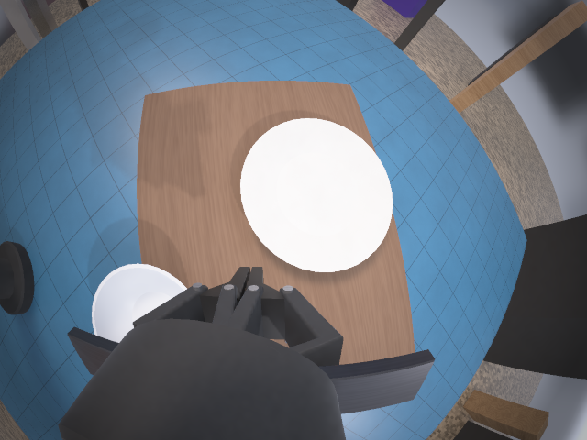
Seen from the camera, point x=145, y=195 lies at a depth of 195 mm.
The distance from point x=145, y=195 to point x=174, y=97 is 123 mm.
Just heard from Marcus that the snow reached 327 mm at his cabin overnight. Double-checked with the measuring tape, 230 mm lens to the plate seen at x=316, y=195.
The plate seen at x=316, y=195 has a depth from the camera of 230 mm.
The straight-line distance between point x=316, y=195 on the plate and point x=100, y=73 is 354 mm.
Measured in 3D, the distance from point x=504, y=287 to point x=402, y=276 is 295 mm.
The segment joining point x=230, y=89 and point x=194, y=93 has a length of 43 mm.
